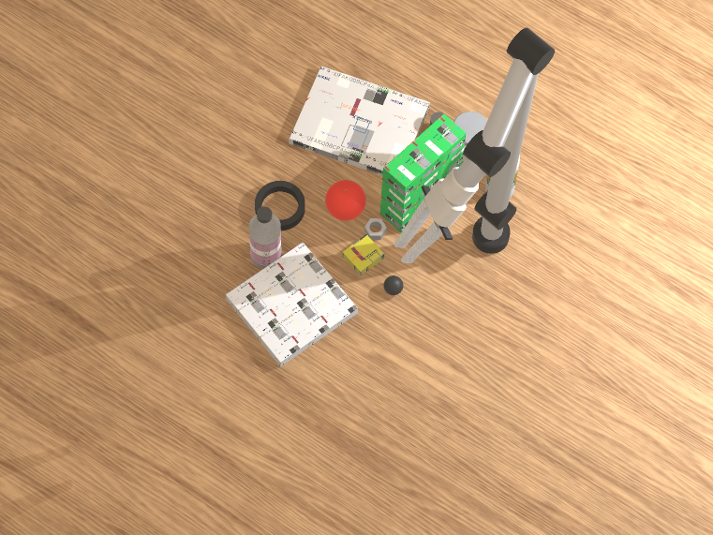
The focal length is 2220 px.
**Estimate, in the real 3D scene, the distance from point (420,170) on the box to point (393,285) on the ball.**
0.25 meters

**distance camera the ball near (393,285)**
4.42 meters

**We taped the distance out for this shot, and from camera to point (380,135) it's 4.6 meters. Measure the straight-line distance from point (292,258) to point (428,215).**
0.49 meters

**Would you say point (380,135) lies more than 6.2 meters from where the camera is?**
no

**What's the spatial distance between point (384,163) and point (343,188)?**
0.13 meters

